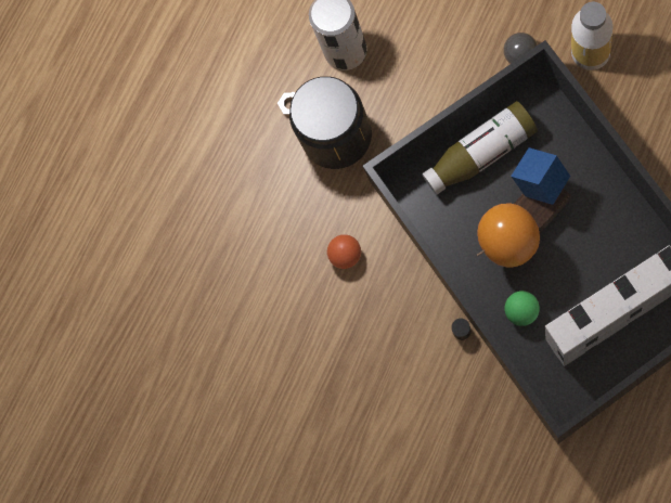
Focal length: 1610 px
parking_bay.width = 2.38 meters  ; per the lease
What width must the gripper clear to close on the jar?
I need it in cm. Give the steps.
Distance ≈ 183.2 cm
Endpoints: (298, 138), (362, 106)
Apparent size = √((362 - 298)² + (138 - 106)²) = 72 px
Real size = distance · apparent size / focal length = 183.2 · 72 / 1610 = 8.2 cm
